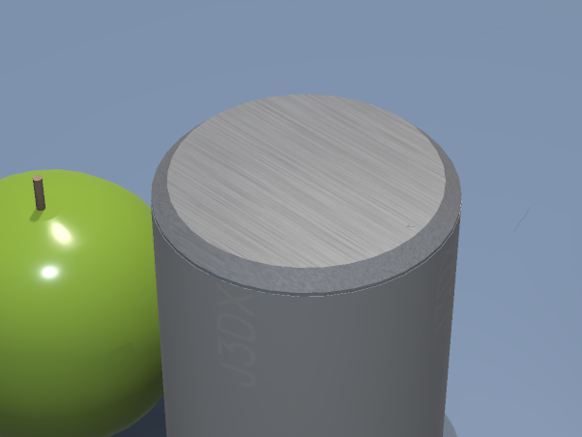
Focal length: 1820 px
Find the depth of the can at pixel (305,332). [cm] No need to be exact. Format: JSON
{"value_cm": 41}
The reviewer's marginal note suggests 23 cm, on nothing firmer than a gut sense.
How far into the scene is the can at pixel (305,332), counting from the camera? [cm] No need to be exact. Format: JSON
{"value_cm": 41}
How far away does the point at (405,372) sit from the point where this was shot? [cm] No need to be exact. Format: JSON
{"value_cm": 43}
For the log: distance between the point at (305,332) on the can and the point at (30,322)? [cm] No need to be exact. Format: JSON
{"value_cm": 9}
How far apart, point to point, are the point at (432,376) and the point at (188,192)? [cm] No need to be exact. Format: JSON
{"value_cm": 8}
